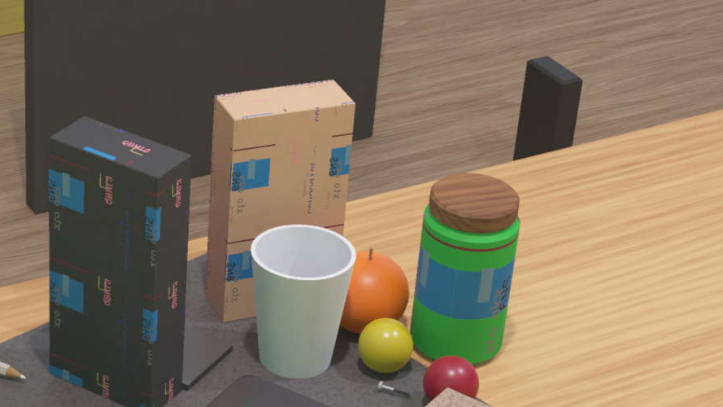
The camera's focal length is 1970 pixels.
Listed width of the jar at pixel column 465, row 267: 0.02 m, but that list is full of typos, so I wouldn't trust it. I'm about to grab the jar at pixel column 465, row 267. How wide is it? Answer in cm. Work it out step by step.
Distance: about 141.0 cm
Edges: (418, 262), (512, 273)
Apparent size = sqrt((512 - 418)^2 + (273 - 262)^2) = 95 px
Physical size = distance * apparent size / focal length = 141.0 * 95 / 1970 = 6.8 cm
